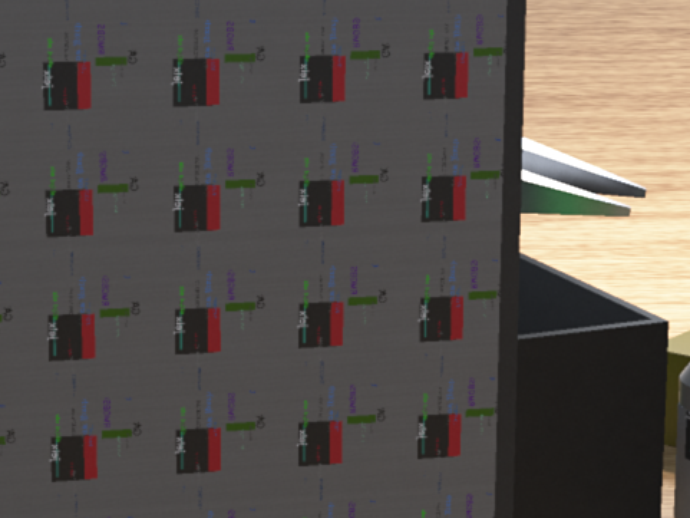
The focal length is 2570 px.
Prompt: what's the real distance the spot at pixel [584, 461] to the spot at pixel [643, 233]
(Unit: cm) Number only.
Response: 97.1

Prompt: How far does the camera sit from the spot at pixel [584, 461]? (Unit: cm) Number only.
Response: 142

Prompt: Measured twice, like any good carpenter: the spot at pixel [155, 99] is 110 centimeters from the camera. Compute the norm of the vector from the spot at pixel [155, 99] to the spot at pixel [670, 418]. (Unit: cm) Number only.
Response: 75.3

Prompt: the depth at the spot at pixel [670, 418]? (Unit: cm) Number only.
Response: 176.5

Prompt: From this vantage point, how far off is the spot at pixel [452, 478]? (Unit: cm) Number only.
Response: 117.1

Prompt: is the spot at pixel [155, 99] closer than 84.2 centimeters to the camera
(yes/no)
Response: No.

